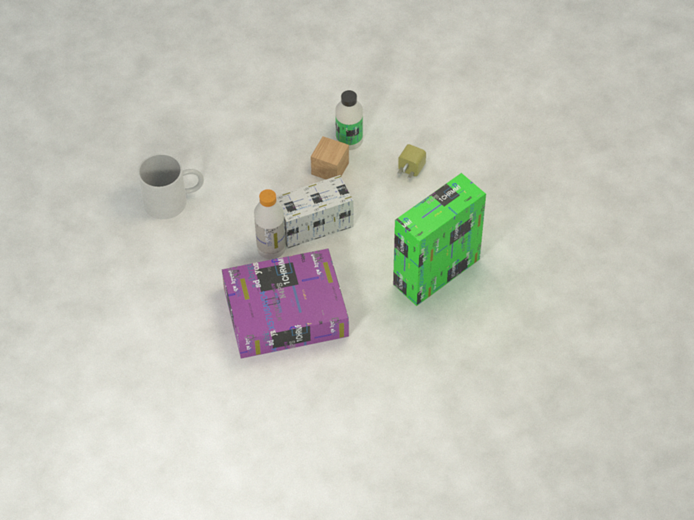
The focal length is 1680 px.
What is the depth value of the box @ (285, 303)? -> 2.94 m
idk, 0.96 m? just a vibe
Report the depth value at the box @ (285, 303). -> 2.94 m
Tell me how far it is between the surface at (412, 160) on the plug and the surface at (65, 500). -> 0.9 m
